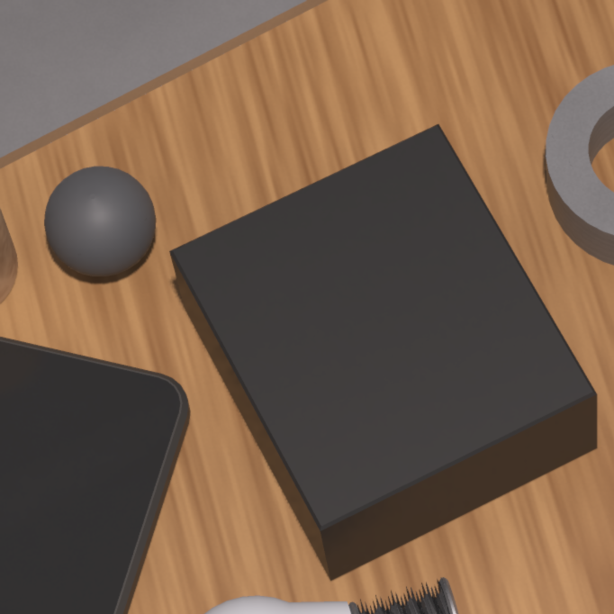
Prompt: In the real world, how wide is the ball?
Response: 2.9 centimetres

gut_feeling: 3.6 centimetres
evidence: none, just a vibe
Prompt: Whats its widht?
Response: 2.9 centimetres

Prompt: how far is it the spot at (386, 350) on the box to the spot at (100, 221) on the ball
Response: 8.9 centimetres

